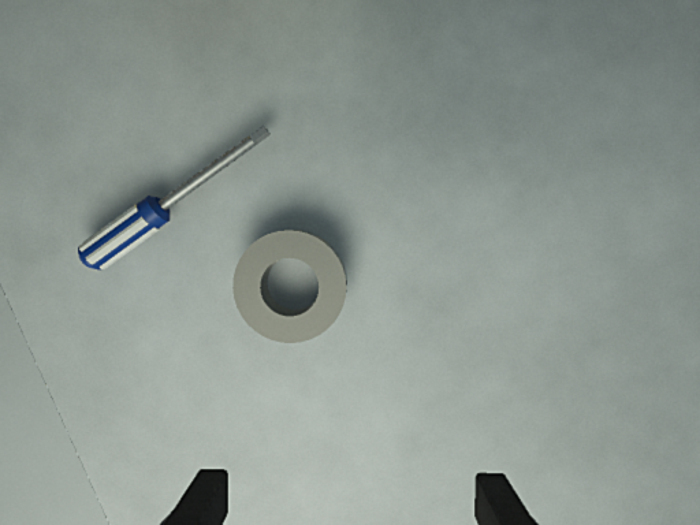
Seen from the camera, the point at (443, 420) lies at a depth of 25.2 centimetres.
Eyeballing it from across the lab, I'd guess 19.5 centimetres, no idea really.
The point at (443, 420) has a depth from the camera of 25.2 centimetres.
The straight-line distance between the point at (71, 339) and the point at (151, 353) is 4.8 centimetres.
